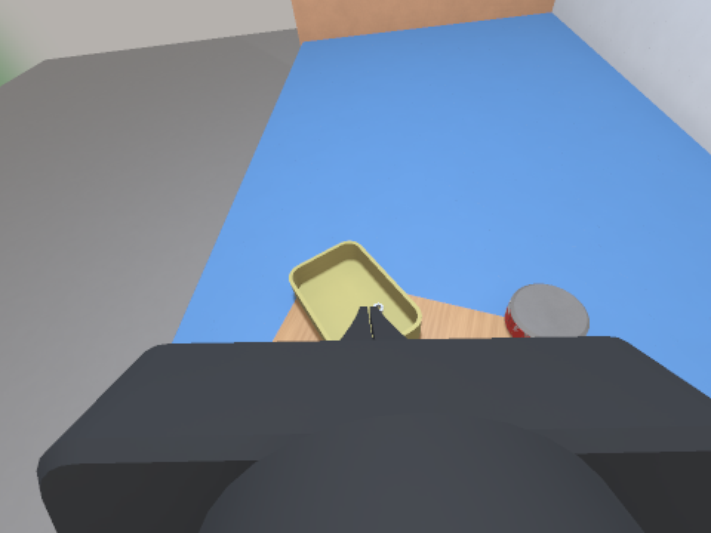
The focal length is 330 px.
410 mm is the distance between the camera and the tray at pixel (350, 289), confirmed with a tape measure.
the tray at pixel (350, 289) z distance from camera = 410 mm
